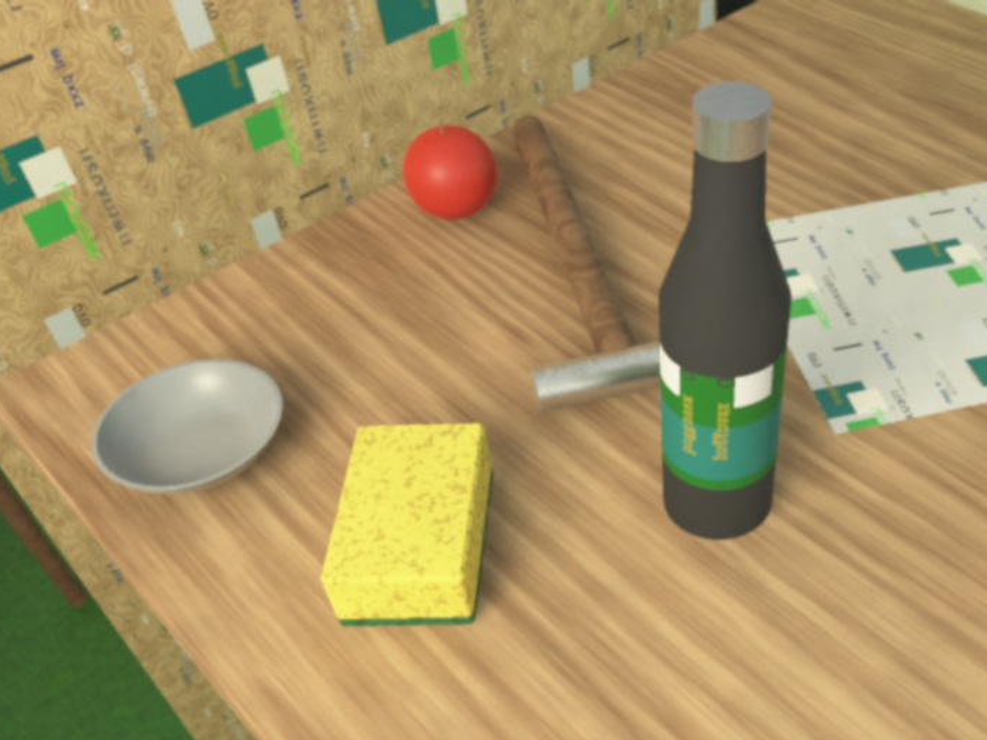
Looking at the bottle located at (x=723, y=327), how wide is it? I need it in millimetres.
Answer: 57 millimeters.
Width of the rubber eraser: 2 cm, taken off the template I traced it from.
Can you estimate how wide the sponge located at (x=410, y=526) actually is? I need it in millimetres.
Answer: 74 millimeters.
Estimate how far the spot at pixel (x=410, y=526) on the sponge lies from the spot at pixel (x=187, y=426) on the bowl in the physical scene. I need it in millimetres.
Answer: 194 millimeters.
